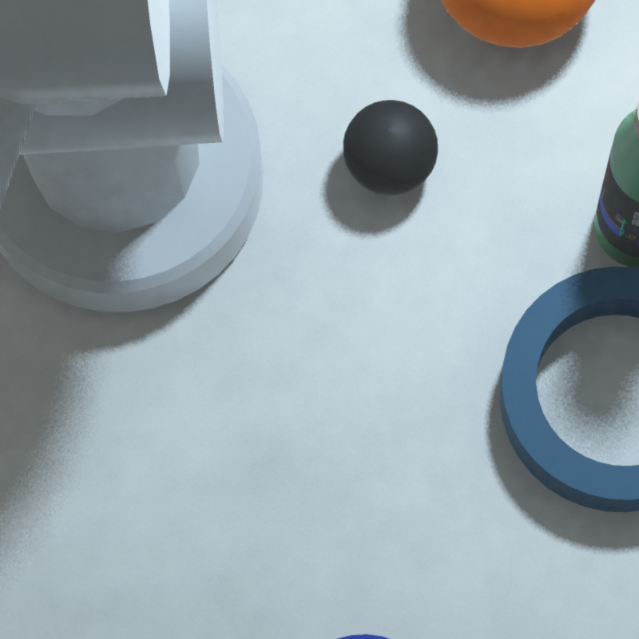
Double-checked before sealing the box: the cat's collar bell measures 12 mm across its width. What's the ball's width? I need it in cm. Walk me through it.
Distance ~ 104.6 cm
Edge pixels: (343, 147), (437, 147)
Span in pixels = 437 - 343 = 94 px
Focal length ~ 2360 px
Actual span = distance * span in pixels / focal length = 104.6 * 94 / 2360 = 4.2 cm
